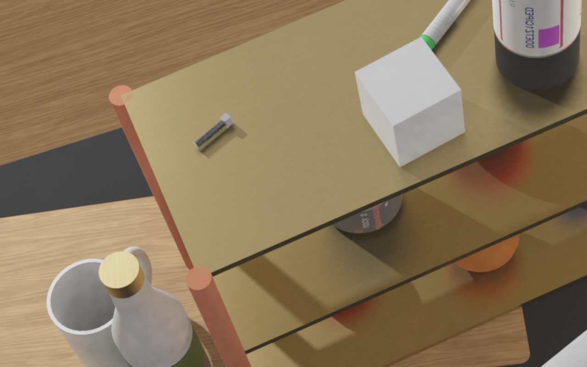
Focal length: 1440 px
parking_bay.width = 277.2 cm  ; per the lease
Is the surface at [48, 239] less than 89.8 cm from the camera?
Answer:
No
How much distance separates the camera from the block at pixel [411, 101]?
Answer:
97.5 cm
